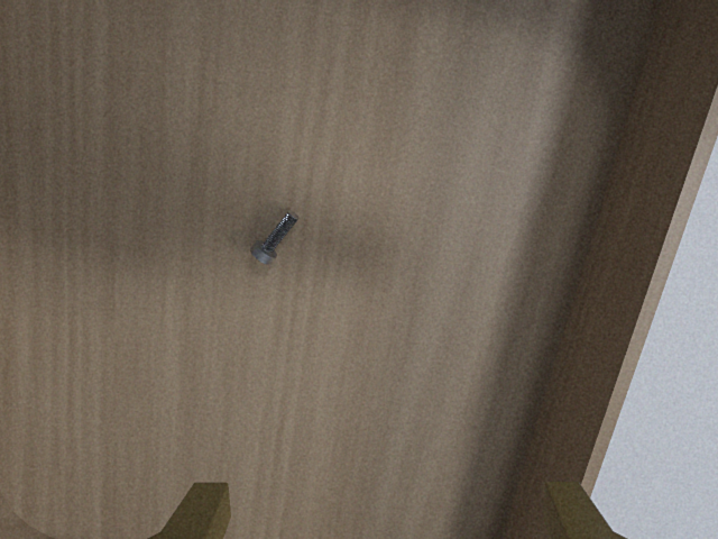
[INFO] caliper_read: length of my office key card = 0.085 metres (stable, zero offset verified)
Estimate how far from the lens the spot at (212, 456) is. 0.263 metres
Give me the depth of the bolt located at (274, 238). 0.221 metres
